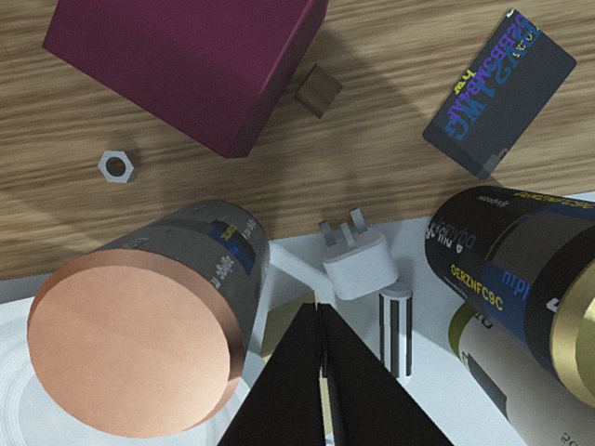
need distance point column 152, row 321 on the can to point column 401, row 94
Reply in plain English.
Straight-line distance, point column 152, row 321 on the can to point column 401, row 94: 18 centimeters.
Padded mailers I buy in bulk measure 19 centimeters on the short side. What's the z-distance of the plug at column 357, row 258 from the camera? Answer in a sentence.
Measured from the camera, the plug at column 357, row 258 is 16.9 centimeters away.
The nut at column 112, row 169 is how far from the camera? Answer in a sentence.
In camera coordinates, the nut at column 112, row 169 has a depth of 18.5 centimeters.
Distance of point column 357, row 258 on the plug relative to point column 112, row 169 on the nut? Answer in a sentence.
The direct distance between point column 112, row 169 on the nut and point column 357, row 258 on the plug works out to 16.4 centimeters.
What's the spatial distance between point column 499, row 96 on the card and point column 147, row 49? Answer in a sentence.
In the real scene, point column 499, row 96 on the card and point column 147, row 49 are separated by 19.7 centimeters, point to point.
